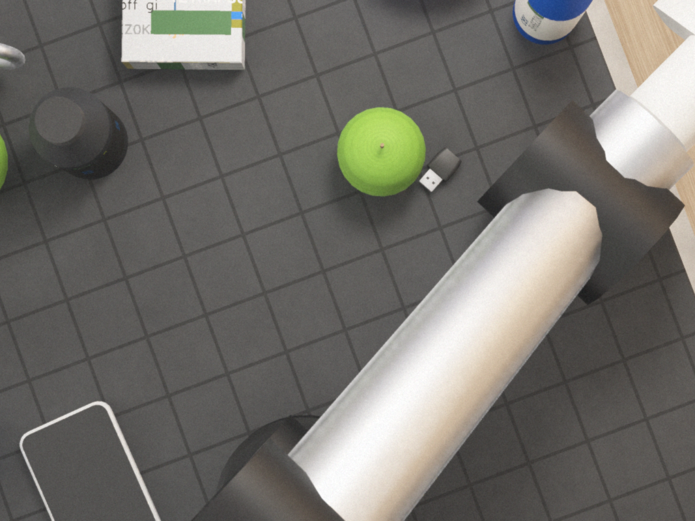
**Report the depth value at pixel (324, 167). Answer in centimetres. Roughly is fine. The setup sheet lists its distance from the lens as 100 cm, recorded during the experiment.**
100 cm

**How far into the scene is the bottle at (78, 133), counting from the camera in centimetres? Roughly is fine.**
90 cm

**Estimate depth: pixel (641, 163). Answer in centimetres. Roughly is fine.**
90 cm

